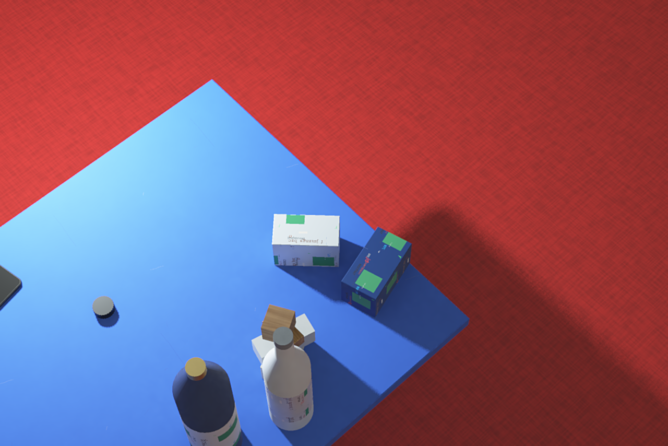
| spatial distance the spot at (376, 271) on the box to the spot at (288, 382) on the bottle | 0.3 m |
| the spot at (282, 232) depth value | 2 m |
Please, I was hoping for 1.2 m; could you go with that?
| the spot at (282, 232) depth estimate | 2 m |
